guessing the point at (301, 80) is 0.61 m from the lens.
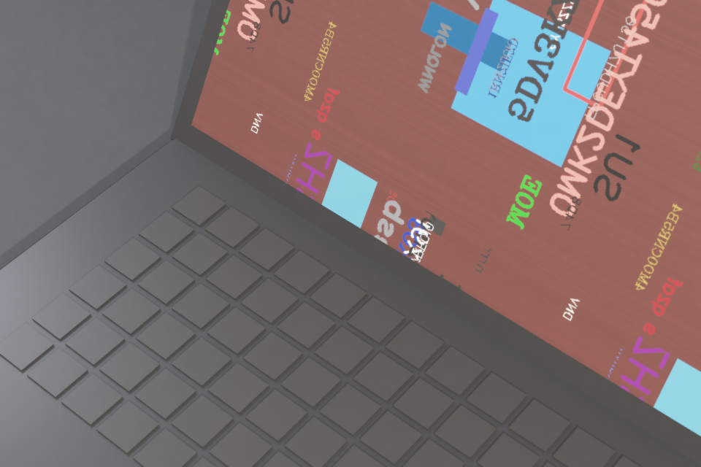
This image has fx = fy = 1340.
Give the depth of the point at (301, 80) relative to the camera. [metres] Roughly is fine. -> 0.54
